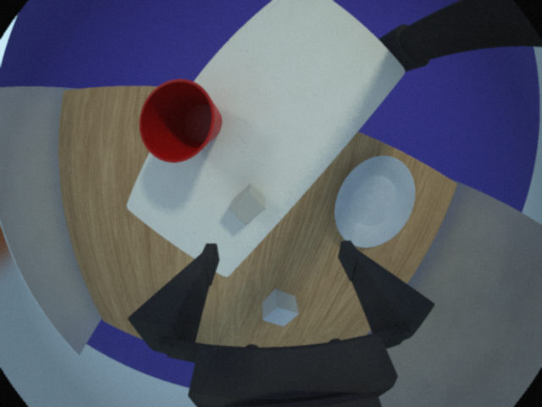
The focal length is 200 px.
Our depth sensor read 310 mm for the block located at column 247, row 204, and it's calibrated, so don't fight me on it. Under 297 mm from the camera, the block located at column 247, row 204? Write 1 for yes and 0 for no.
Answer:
0
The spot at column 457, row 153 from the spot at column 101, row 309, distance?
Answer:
2585 mm
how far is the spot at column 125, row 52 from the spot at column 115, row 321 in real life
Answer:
1607 mm
